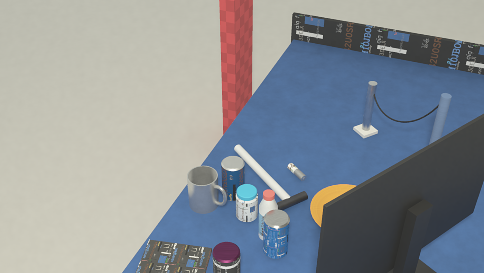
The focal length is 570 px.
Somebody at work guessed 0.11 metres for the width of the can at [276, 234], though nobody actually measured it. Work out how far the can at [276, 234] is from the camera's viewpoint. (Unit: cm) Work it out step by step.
True span ≈ 6.3 cm
Edges: (263, 233), (288, 234)
Span in the image = √((288 − 263)² + (234 − 233)²) = 25 px
Distance = focal length × true span ÷ span in the image = 570 × 6.3 ÷ 25 = 143.6 cm
